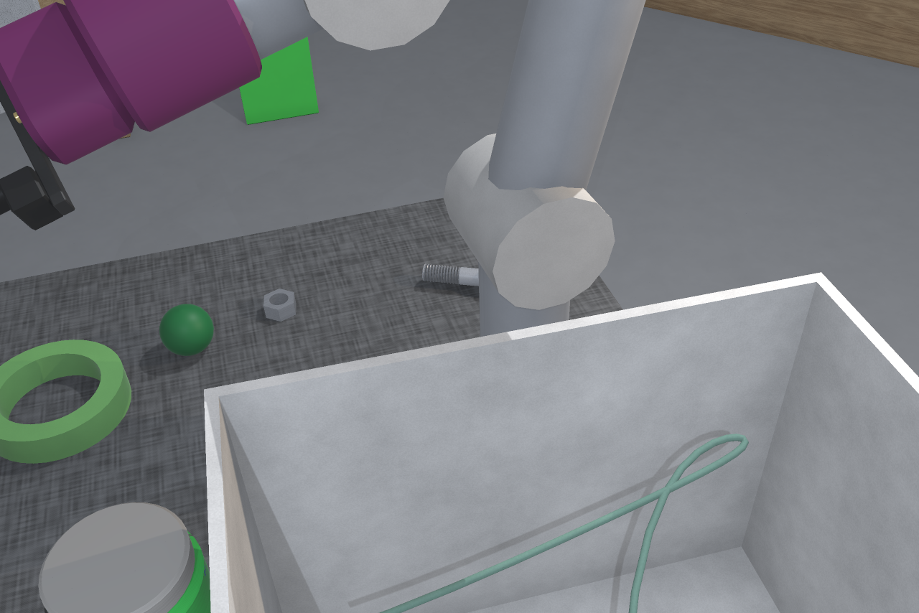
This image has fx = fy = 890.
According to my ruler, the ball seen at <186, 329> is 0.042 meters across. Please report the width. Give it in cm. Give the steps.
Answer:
True size = 4.2 cm (given)
Answer: 4.2 cm
